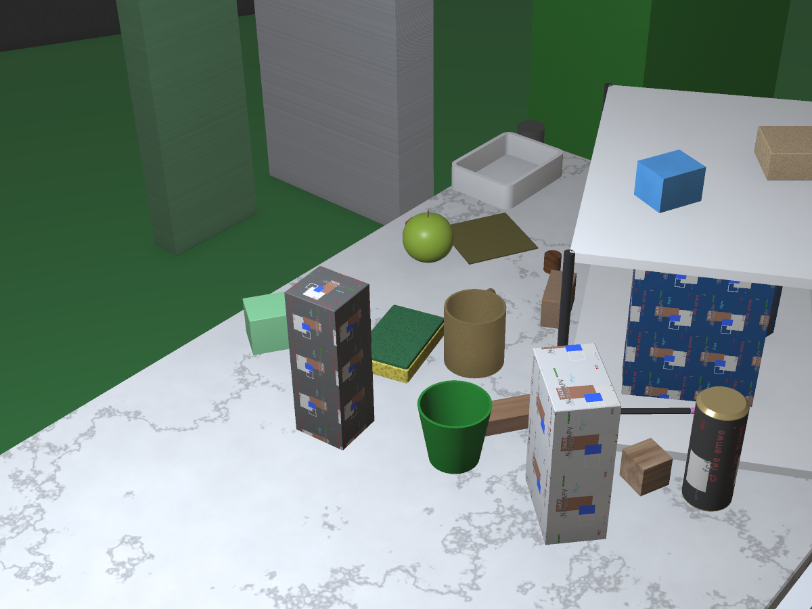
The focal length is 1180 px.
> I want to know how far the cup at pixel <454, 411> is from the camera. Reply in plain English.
About 4.4 feet from the camera.
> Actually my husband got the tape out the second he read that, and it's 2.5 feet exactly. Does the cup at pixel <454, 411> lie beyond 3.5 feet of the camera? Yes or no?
No
